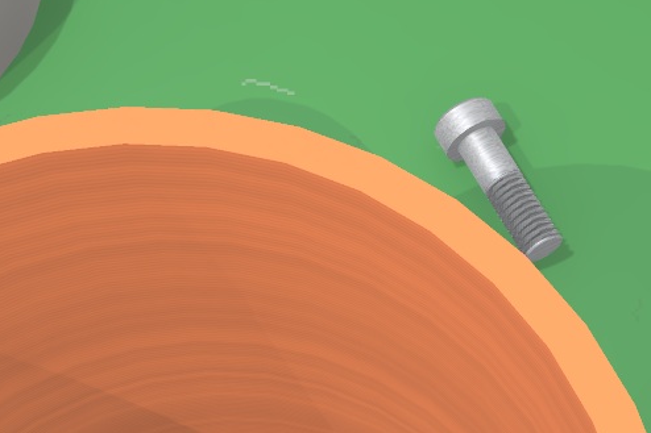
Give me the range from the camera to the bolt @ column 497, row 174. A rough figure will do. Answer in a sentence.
The bolt @ column 497, row 174 has a depth from the camera of 0.2m.
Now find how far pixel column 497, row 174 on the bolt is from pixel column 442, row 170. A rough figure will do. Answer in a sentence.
The direct distance between pixel column 497, row 174 on the bolt and pixel column 442, row 170 works out to 0.01m.
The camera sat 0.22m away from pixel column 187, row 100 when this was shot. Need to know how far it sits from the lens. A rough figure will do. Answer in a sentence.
The camera is separated from pixel column 187, row 100 by 0.22m.
